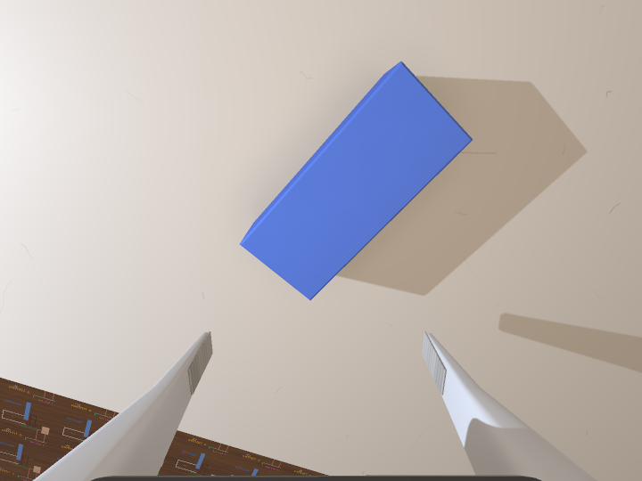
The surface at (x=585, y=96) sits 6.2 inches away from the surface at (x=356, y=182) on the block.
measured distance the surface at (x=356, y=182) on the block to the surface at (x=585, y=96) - 6.2 inches
